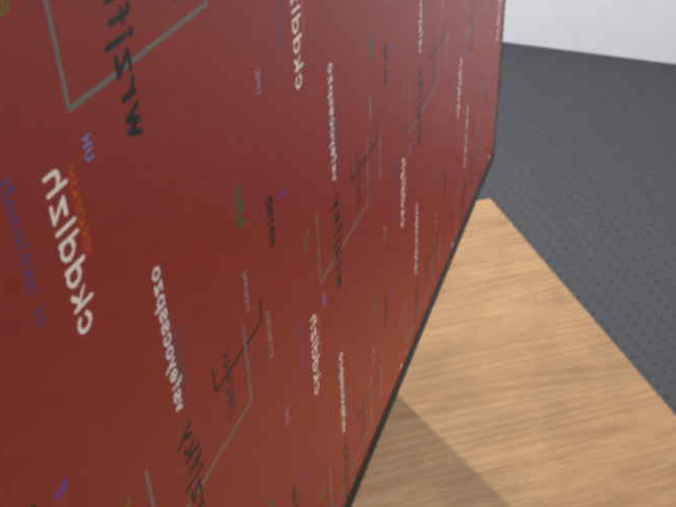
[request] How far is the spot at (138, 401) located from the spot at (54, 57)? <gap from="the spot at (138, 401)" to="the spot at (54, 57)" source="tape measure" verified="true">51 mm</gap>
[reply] It's 51 mm, as stated.
